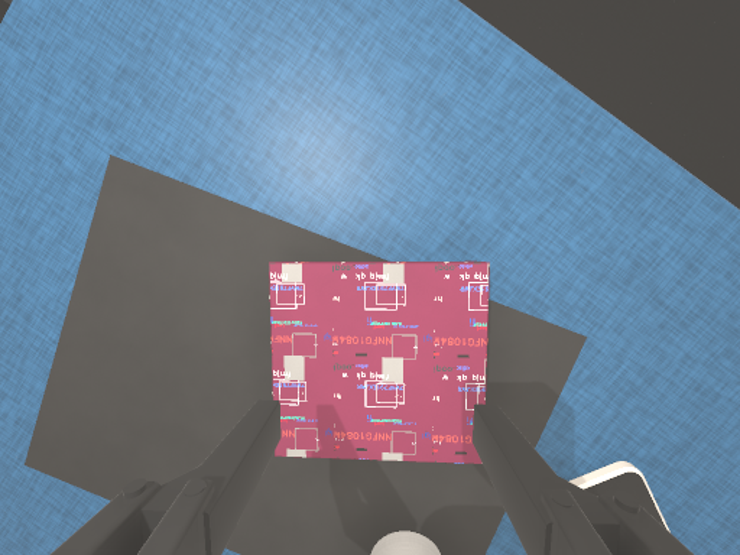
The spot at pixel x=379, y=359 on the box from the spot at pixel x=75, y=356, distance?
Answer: 214 millimetres
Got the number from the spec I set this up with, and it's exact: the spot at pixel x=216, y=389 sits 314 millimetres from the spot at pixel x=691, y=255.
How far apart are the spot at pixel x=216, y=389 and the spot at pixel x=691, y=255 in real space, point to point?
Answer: 314 millimetres
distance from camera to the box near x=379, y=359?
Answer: 164 millimetres
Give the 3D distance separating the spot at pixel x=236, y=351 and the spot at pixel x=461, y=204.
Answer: 176 millimetres
